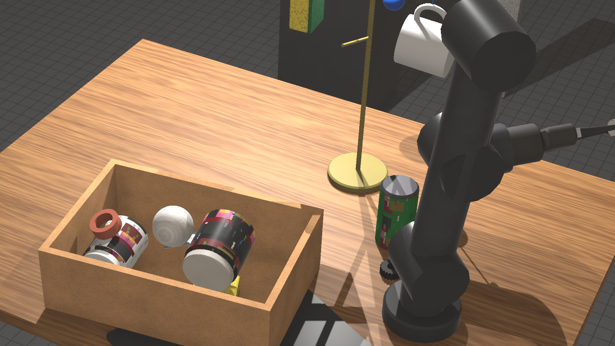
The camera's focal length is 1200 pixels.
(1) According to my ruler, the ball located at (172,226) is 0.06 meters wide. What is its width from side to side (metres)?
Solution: 0.06 meters.
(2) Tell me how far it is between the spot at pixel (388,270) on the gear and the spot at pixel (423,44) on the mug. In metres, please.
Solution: 0.35 meters.
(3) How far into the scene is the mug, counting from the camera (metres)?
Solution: 1.83 meters.
